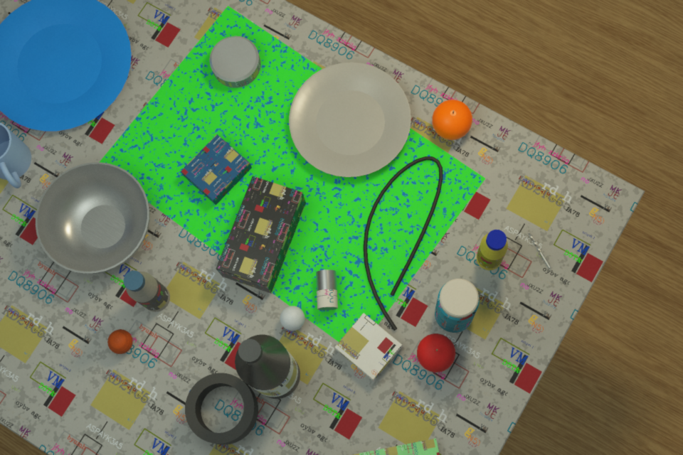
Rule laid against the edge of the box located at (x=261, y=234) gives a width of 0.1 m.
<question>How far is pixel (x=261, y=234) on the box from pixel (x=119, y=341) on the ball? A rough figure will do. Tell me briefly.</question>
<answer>Straight line: 0.3 m.</answer>
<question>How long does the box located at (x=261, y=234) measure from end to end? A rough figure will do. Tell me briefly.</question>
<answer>0.2 m end to end.</answer>
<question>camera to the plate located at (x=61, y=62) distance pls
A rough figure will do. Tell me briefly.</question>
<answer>Depth: 1.8 m.</answer>
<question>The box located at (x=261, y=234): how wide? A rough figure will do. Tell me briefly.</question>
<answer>0.1 m</answer>
